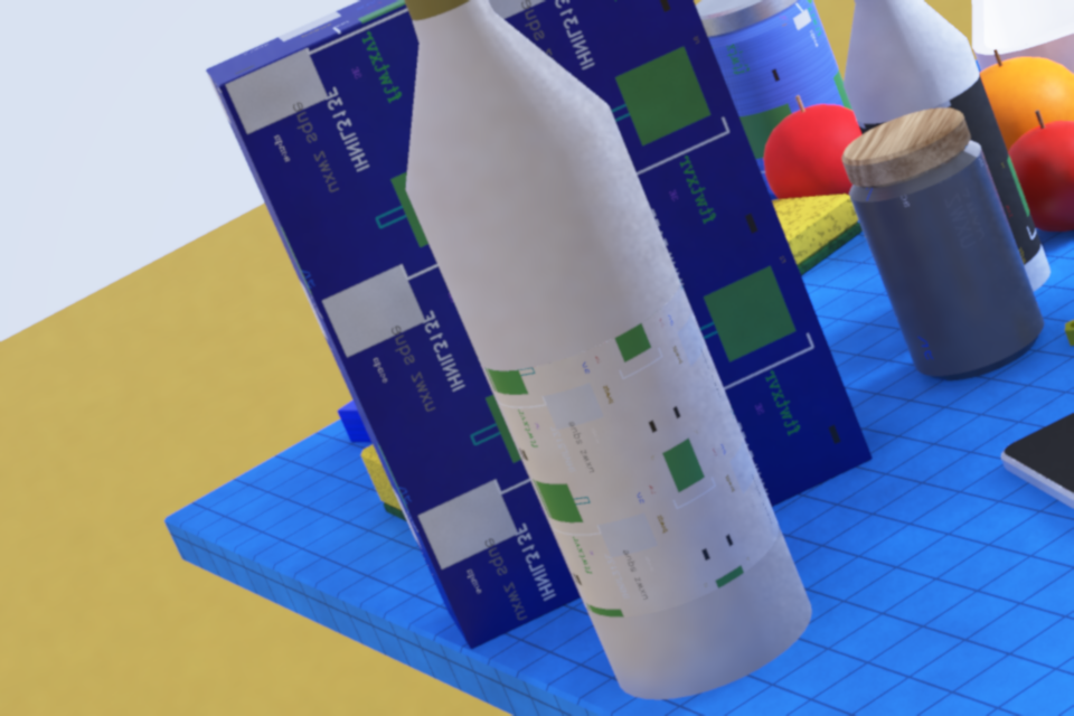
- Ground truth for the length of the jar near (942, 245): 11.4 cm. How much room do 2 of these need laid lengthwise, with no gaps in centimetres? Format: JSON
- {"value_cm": 22.8}
